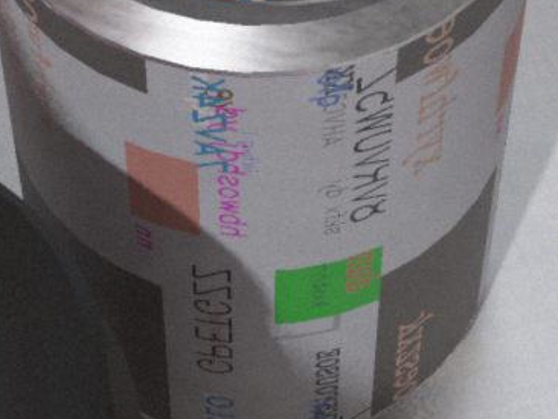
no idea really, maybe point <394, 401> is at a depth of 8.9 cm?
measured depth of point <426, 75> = 32.1 cm
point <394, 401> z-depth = 39.7 cm
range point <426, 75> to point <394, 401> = 9 cm
